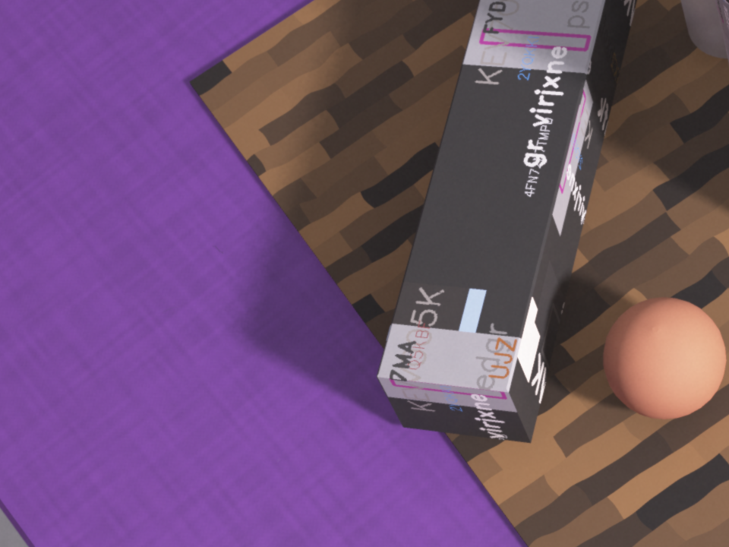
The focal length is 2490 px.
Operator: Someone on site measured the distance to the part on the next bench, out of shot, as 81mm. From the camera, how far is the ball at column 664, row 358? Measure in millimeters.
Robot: 793mm.
